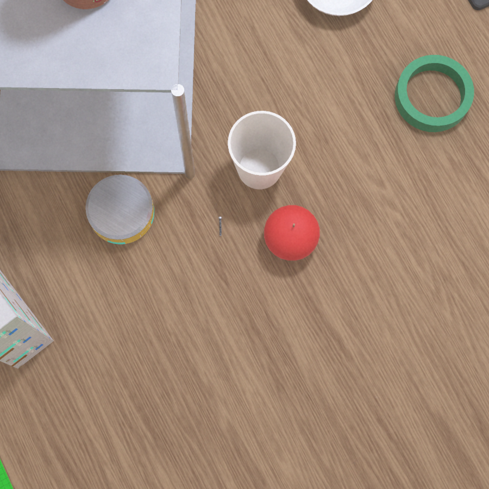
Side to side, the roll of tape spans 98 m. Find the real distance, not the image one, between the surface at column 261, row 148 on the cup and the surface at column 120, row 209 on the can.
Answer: 203 mm
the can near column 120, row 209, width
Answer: 84 mm
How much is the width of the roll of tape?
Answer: Roughly 98 mm. The 98 m figure must have the wrong number or unit.
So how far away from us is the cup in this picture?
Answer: 1198 mm
